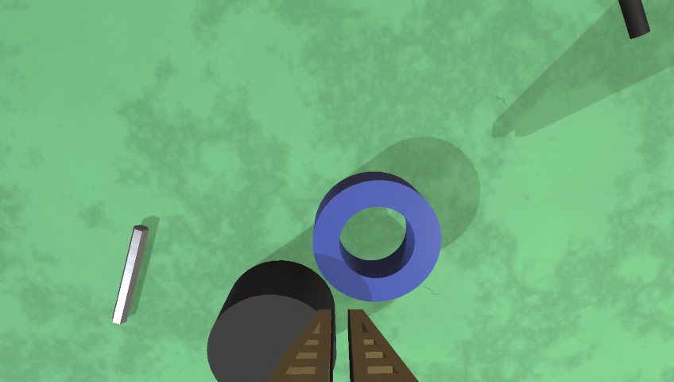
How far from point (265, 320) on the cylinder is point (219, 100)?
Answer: 94 mm.
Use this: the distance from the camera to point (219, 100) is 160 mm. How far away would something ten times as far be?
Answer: 1600 mm.
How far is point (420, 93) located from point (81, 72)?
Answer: 135 mm.
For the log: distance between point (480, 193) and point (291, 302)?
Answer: 92 mm.
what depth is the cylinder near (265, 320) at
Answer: 149 mm.
